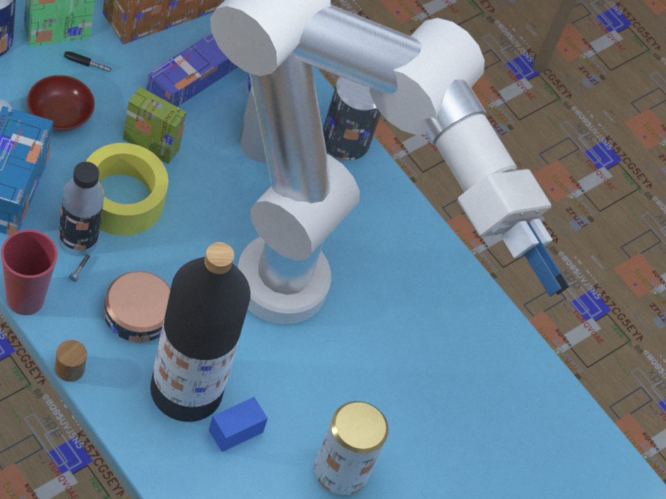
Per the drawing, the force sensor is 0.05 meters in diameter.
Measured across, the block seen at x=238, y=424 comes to 0.04 meters.
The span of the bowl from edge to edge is 0.08 meters.
